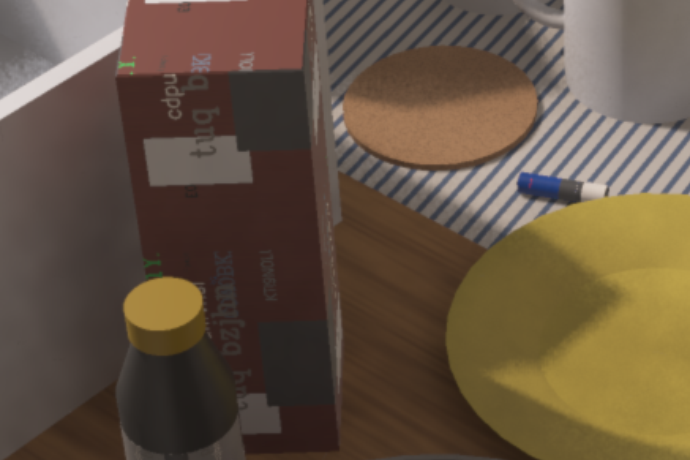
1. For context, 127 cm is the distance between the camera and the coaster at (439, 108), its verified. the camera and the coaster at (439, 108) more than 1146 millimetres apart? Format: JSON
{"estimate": true}
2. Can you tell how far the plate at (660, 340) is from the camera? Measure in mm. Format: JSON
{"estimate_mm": 1129}
